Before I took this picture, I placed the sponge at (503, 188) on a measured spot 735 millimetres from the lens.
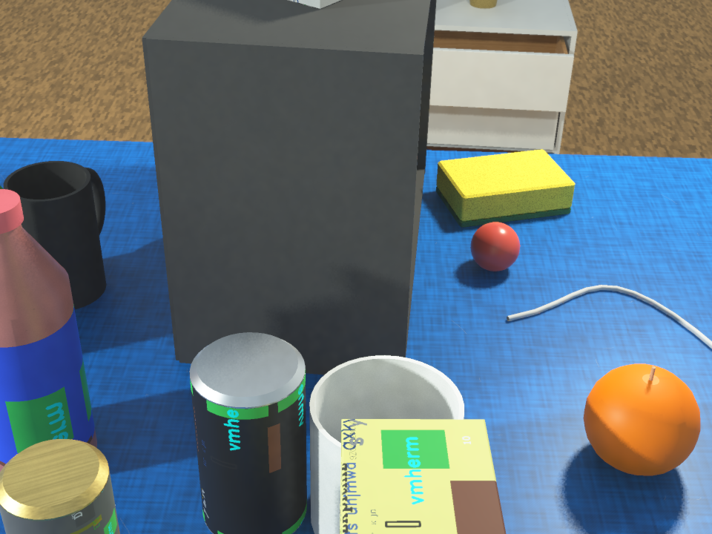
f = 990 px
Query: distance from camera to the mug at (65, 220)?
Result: 609 millimetres
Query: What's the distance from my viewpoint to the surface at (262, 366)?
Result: 449 millimetres
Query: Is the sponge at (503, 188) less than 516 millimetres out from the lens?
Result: no
